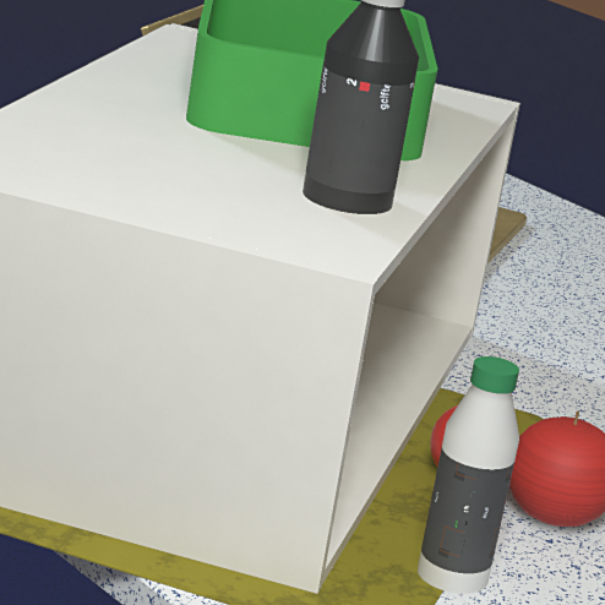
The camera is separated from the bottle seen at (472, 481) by 1.24 m.
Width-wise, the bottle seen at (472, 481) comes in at 0.05 m.
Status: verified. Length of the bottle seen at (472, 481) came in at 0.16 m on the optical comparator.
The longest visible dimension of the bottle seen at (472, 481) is 0.16 m.
